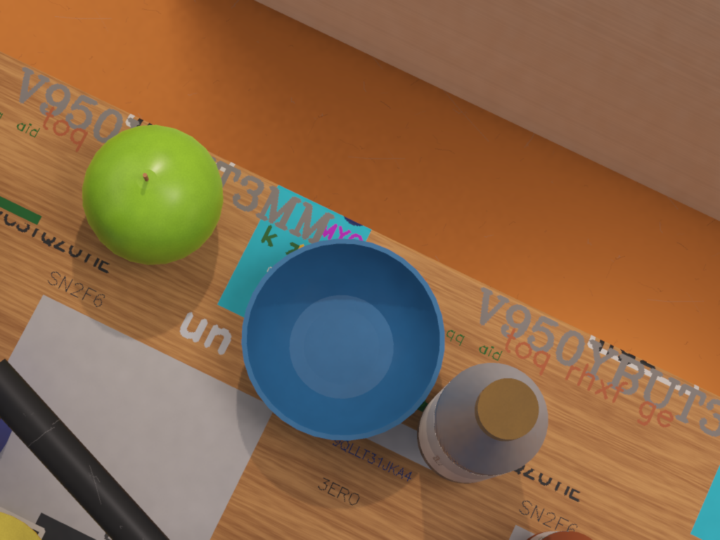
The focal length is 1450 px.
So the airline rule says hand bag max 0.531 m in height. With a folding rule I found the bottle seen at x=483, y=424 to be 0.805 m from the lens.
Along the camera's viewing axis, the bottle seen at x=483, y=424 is 0.805 m out.
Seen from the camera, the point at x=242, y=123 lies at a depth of 1.85 m.
